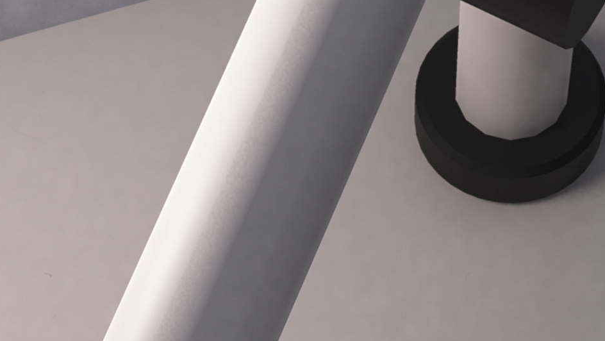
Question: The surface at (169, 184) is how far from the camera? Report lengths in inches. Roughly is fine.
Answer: about 58 inches

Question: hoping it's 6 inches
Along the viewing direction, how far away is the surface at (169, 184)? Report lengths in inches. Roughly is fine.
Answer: about 58 inches

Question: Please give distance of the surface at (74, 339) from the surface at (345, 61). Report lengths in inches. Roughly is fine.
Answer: about 18 inches

